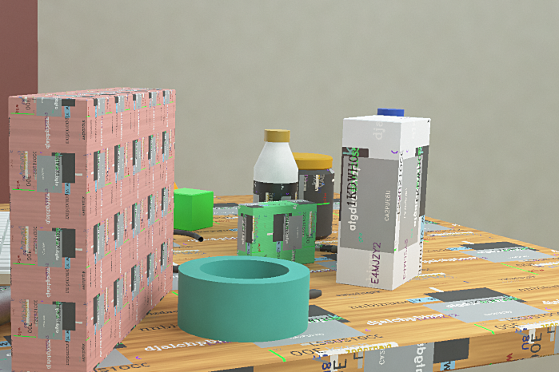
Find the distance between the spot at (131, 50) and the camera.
about 3.488m

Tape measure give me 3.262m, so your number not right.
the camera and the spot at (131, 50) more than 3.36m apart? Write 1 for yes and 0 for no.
0

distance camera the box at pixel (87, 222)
about 0.617m

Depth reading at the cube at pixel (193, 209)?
about 1.176m

